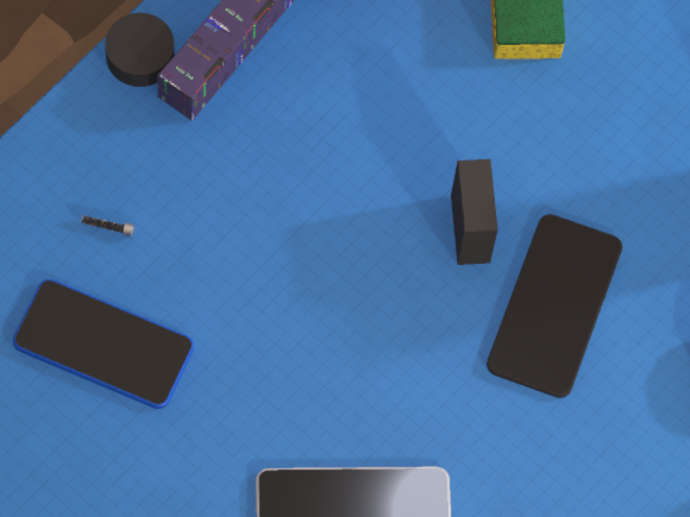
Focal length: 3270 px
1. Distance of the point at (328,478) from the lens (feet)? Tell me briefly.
Roughly 8.9 feet from the viewpoint.
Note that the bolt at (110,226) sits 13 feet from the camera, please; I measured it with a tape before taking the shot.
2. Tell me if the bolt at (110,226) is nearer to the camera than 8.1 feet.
No
